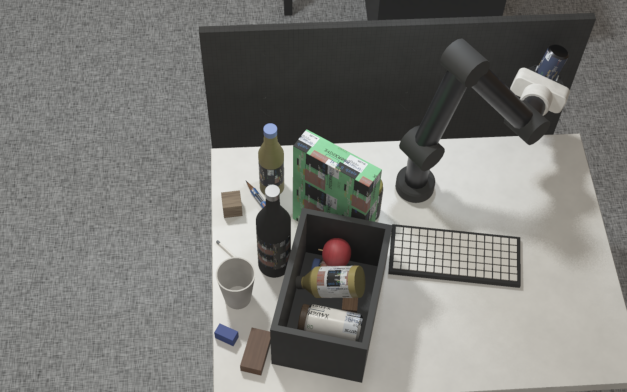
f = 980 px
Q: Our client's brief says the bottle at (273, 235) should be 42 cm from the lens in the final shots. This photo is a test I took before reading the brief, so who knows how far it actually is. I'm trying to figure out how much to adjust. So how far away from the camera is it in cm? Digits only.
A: 209
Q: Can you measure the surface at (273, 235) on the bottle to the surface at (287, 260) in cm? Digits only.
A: 14
